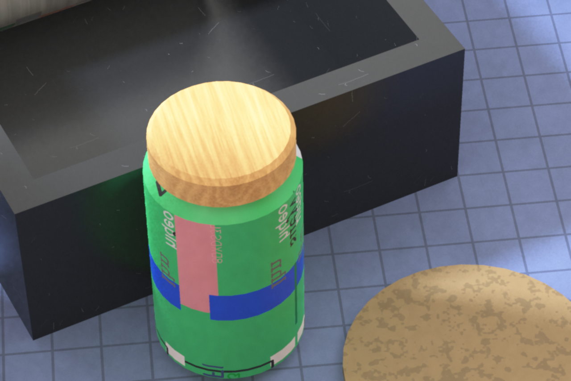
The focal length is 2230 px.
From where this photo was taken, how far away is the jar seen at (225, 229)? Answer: About 82.4 centimetres.
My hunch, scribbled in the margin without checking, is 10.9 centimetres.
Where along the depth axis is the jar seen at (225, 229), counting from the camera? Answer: About 82.4 centimetres.
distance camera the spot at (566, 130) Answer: About 99 centimetres.
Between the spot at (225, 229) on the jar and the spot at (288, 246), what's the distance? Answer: About 3.5 centimetres.
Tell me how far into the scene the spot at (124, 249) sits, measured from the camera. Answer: About 89.9 centimetres.
